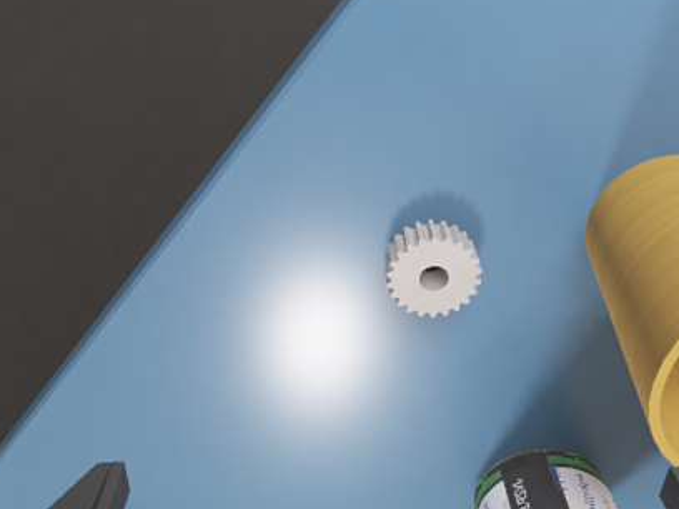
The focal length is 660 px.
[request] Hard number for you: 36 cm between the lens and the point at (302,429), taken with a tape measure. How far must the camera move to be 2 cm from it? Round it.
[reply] 34 cm
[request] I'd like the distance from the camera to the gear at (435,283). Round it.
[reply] 30 cm
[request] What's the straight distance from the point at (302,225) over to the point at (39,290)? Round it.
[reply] 118 cm
